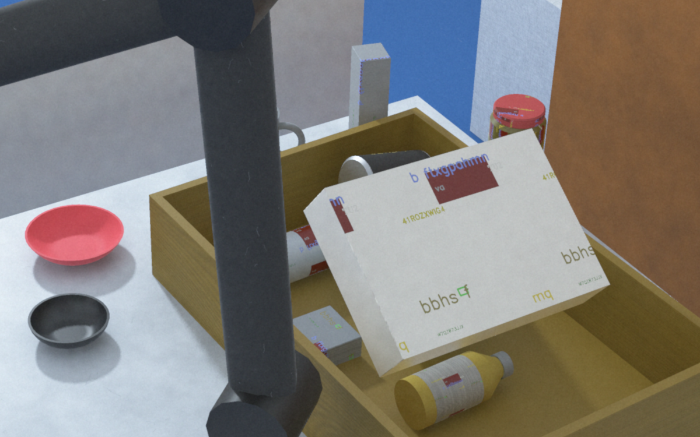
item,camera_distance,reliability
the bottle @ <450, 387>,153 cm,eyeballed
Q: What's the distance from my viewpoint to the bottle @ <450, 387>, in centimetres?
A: Close to 182 cm.
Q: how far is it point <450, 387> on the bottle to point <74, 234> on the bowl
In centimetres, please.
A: 58 cm
